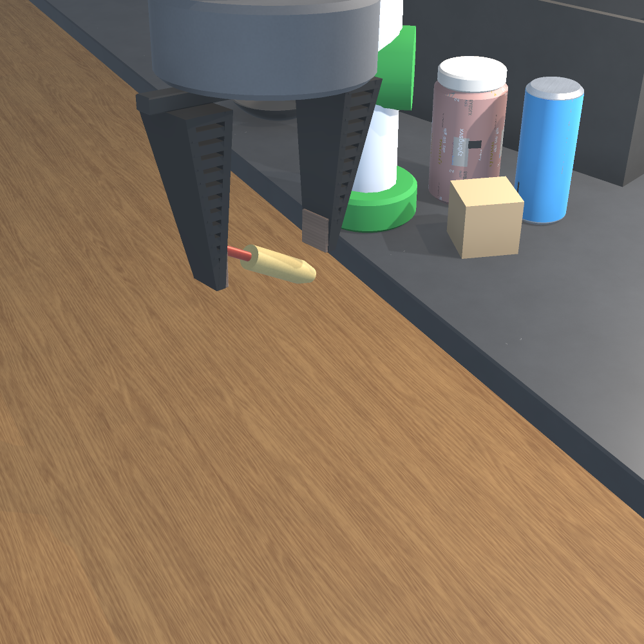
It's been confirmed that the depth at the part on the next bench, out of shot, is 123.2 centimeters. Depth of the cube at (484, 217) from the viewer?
Around 83.5 centimeters
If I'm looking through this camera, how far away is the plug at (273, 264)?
Around 38.2 centimeters
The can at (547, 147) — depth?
Around 85.9 centimeters
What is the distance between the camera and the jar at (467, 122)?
Around 88.5 centimeters
